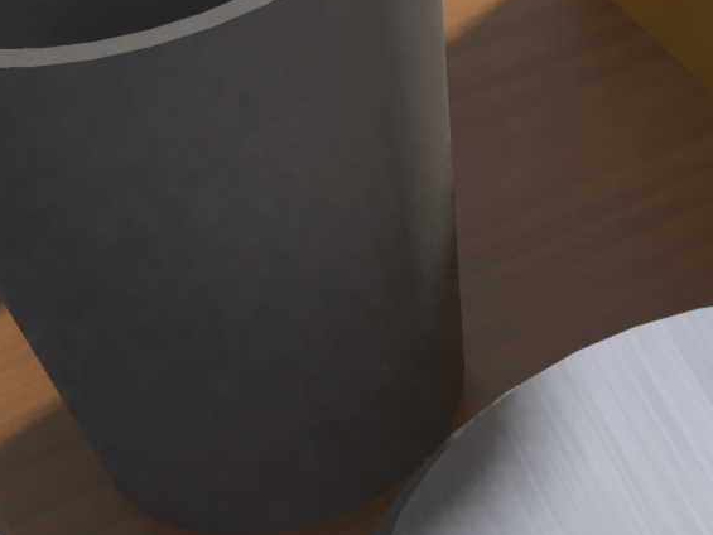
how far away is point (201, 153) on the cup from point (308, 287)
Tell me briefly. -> About 2.4 centimeters.
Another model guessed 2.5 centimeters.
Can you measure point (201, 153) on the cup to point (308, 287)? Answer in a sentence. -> They're about 2.4 centimeters apart.
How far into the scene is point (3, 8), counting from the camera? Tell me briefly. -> Roughly 27.1 centimeters from the viewpoint.
